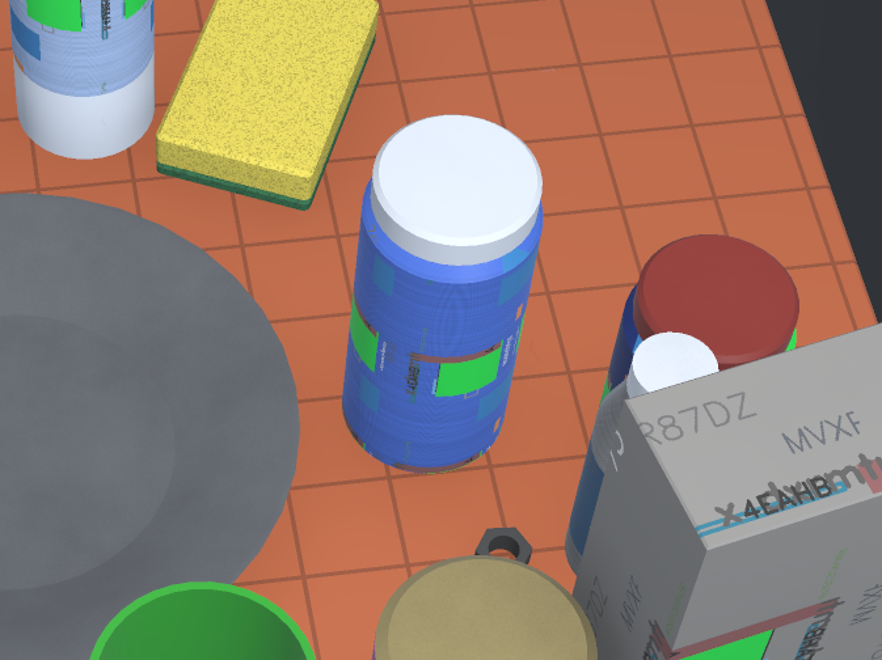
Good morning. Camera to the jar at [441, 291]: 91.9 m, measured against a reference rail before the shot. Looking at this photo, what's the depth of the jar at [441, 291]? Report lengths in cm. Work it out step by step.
91.9 m can't be right, so I'll go by the picture.
Real span ≈ 6.3 cm
Edges: (354, 285), (525, 303)
Span in pixels = √((525 − 354)² + (303 − 285)²) = 172 px
Focal length ≈ 2520 px
Depth = focal length × real span / span in pixels = 2520 × 6.3 / 172 = 92.3 cm
